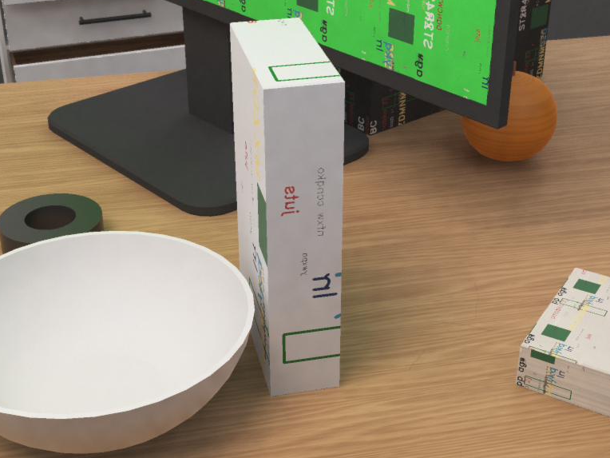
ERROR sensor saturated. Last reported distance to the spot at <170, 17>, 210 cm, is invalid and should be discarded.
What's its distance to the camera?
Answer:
248.5 cm
